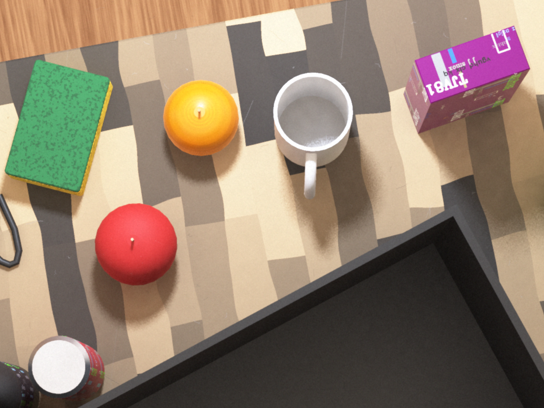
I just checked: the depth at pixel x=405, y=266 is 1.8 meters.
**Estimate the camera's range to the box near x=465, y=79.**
Around 1.65 meters.

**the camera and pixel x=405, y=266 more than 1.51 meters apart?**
Yes.

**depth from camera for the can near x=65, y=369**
Around 1.66 meters.

